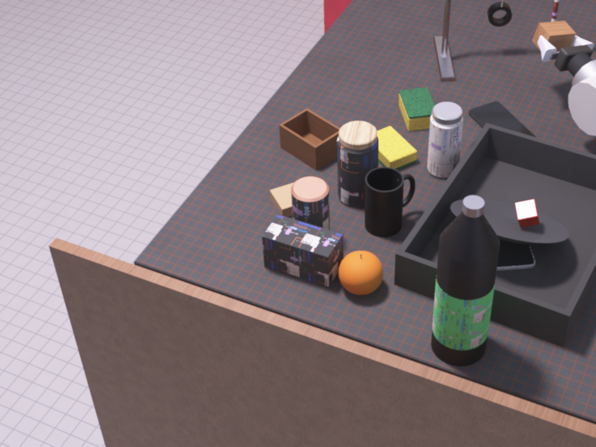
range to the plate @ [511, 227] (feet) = 5.9
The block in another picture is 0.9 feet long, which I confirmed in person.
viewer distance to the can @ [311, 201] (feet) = 5.8
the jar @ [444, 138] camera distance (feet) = 6.2
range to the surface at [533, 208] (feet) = 5.8
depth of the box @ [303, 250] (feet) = 5.7
